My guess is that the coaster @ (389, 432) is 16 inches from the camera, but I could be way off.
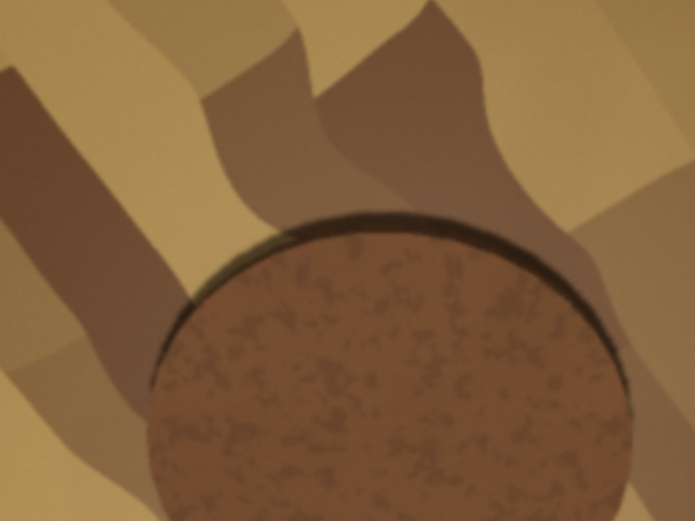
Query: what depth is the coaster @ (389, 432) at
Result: 10.4 inches
